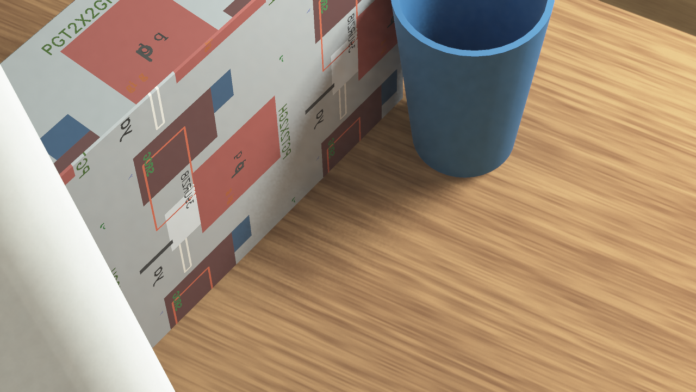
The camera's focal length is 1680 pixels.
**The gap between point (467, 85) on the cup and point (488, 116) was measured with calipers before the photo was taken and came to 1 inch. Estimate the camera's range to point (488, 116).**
24.6 inches

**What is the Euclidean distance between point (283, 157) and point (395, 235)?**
2.3 inches

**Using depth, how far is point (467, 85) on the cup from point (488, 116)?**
1 inch

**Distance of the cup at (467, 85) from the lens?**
23.8 inches

